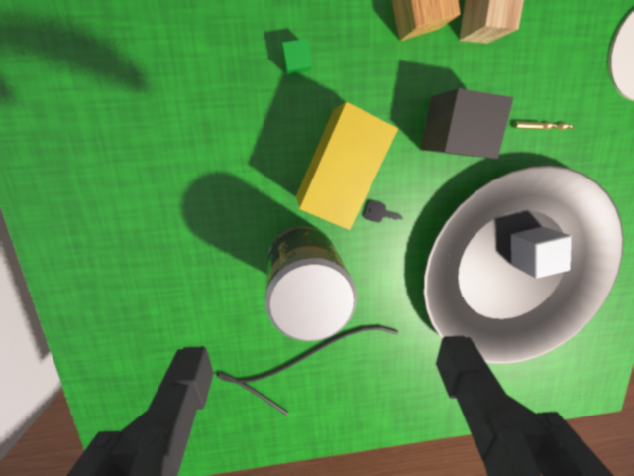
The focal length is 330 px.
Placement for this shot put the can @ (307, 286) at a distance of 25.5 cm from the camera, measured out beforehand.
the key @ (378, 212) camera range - 35.7 cm
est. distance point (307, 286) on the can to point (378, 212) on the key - 14.2 cm
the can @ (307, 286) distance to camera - 25.5 cm
